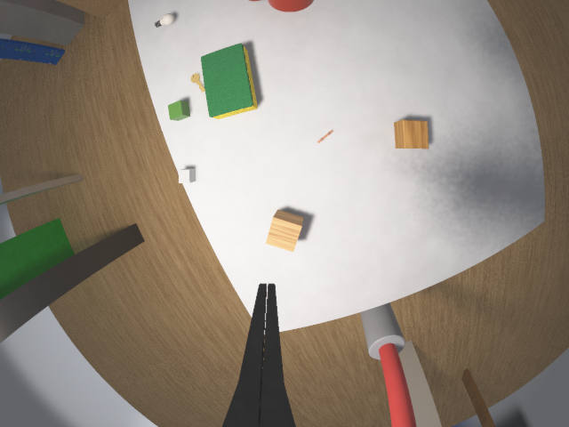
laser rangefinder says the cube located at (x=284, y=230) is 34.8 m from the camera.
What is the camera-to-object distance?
About 34.8 cm, going by the photo. Is 34.8 m a typo?

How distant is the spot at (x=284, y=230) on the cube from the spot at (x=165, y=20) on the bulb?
roughly 47 cm

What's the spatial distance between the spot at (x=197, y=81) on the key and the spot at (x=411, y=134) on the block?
roughly 36.6 cm

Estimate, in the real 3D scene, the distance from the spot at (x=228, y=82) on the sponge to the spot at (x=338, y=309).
roughly 46.2 cm

